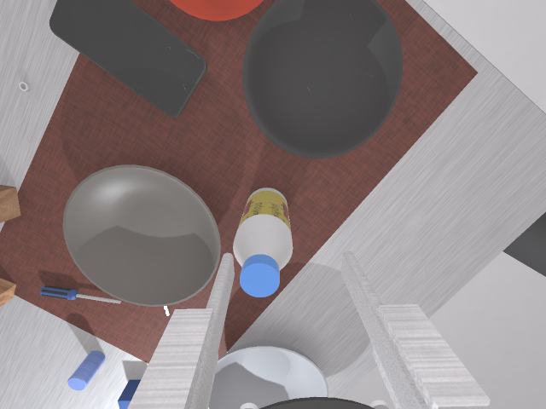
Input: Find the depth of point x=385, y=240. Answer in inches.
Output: approx. 14.4 inches
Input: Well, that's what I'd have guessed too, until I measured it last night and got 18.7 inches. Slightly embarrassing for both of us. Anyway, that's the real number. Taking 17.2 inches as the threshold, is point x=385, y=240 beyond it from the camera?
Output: yes
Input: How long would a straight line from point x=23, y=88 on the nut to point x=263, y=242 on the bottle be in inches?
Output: approx. 17.5 inches
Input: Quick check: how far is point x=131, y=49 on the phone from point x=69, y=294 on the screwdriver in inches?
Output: approx. 17.9 inches
